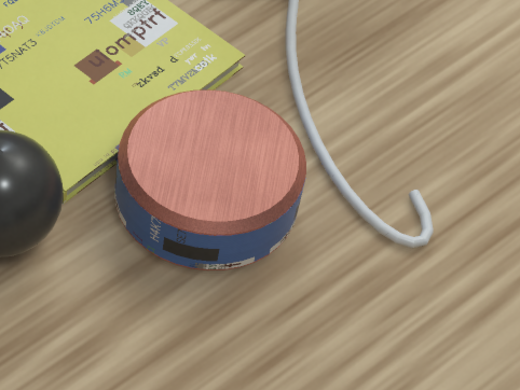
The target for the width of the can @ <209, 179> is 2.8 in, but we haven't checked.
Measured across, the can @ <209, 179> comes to 3.3 in.
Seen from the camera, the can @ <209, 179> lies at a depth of 29 in.
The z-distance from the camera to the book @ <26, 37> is 32.4 in.
